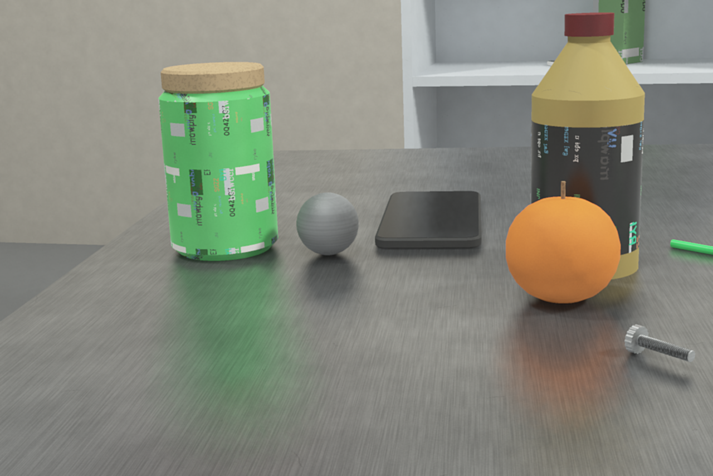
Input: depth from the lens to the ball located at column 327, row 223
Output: That's 67.6 centimeters.
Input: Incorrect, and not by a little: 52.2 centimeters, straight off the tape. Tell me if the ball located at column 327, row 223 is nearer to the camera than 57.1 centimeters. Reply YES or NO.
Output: YES.
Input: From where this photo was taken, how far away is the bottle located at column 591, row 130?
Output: The camera is 46.1 centimeters from the bottle located at column 591, row 130.
